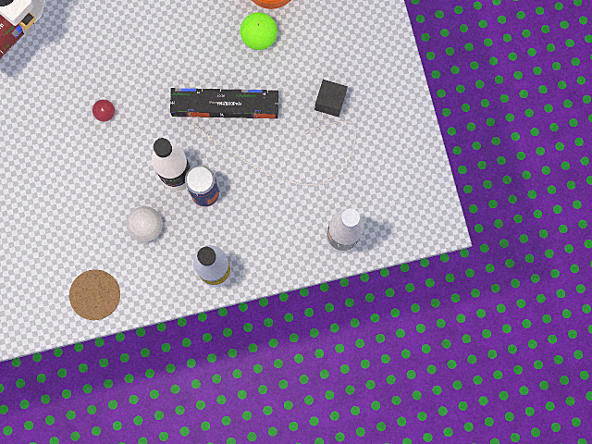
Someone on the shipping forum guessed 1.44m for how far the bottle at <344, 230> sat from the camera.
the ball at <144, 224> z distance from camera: 1.75m
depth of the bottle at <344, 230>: 1.64m
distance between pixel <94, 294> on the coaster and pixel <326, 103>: 0.56m
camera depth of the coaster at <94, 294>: 1.79m
